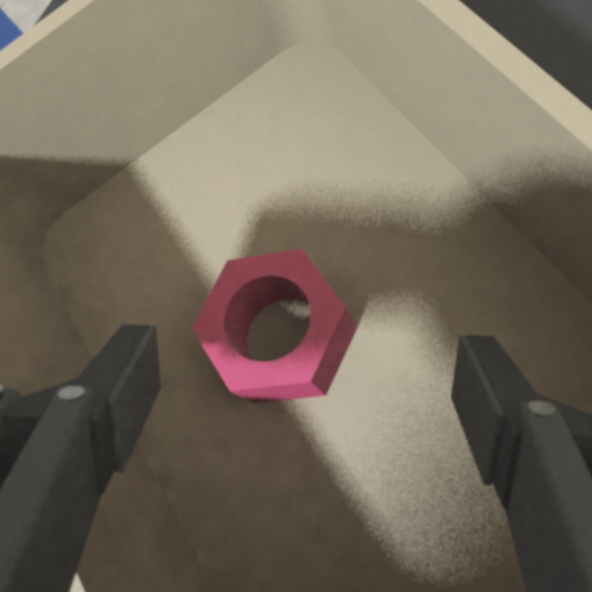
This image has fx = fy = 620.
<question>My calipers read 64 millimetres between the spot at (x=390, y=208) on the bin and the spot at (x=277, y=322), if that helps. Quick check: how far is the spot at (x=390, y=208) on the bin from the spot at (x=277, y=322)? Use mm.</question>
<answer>64 millimetres</answer>
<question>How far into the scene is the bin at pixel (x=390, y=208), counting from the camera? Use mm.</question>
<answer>246 millimetres</answer>
